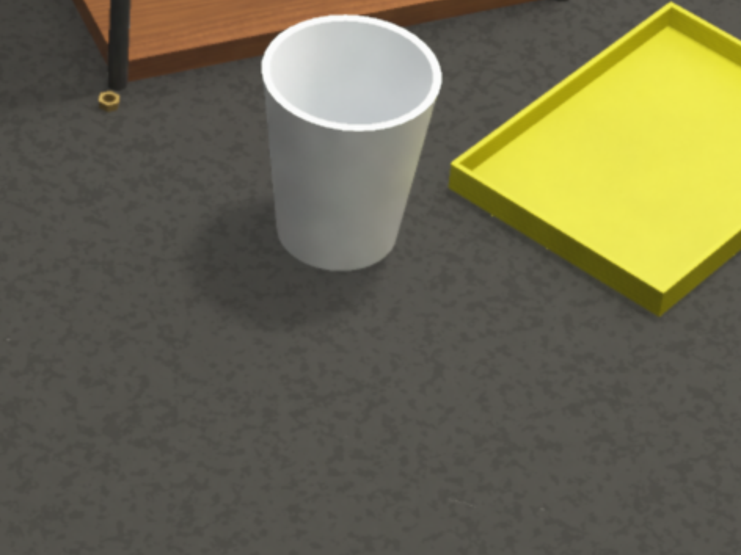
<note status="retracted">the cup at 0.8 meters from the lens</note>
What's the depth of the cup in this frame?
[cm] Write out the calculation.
True size ≈ 12.0 cm
Edges: (299, 258), (366, 18)
Size in pixels = sqrt((366 - 299)^2 + (258 - 18)^2) = 249 px
Focal length ≈ 3480 px
Depth = focal length * true size / size in pixels = 3480 * 12.0 / 249 = 167.7 cm
